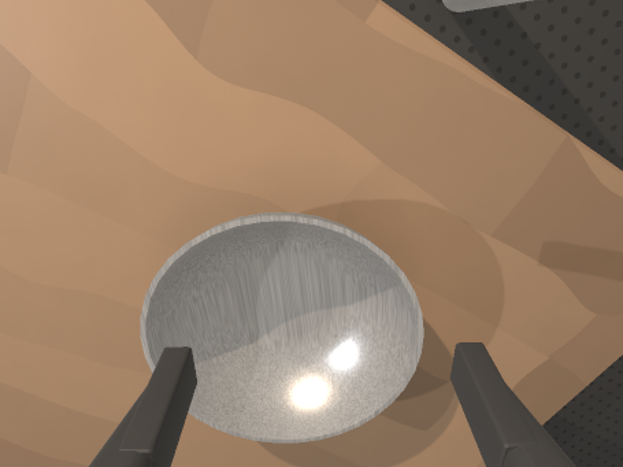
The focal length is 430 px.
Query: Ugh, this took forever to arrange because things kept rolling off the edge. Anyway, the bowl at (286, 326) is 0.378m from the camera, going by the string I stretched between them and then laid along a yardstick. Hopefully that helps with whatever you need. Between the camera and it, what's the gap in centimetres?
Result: 37.8
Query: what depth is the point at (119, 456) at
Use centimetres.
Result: 12.1
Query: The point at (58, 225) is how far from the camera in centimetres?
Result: 34.1
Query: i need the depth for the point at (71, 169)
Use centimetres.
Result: 32.2
